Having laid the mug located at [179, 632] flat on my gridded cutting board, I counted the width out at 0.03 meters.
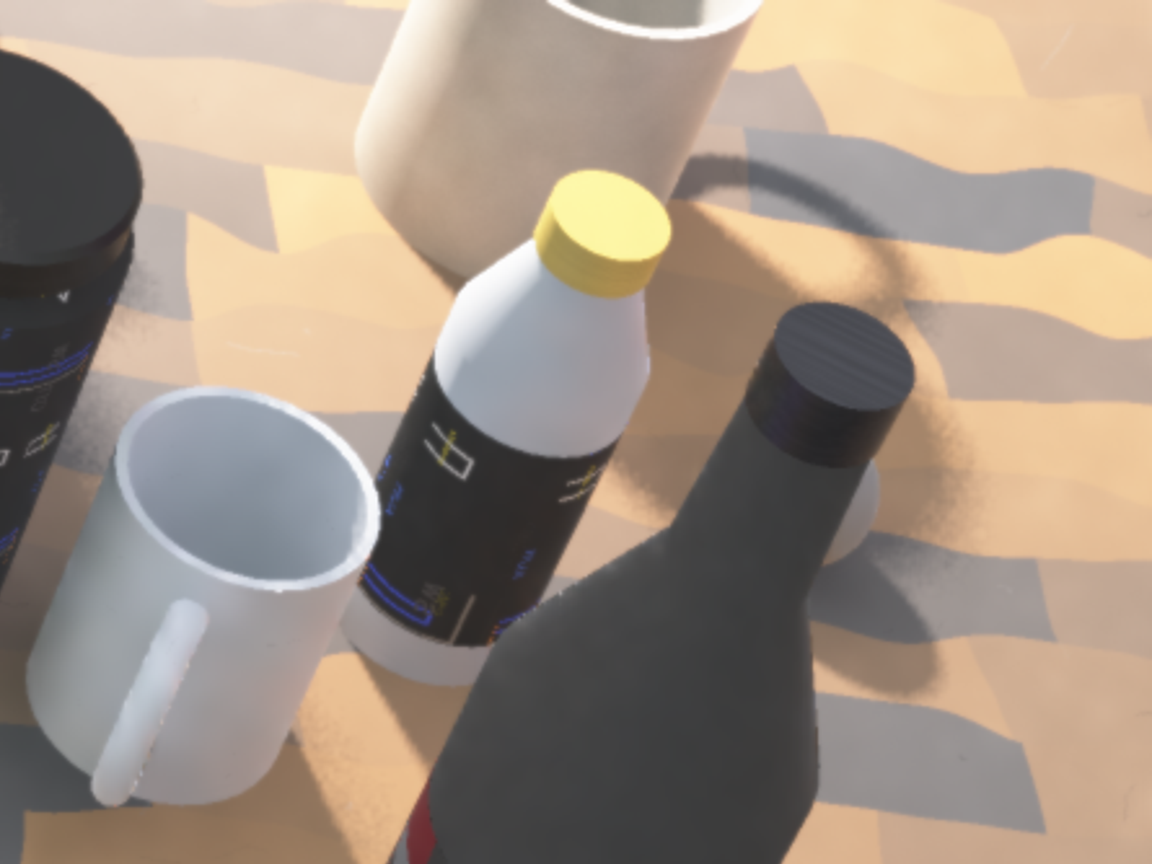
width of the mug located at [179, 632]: 0.03 meters
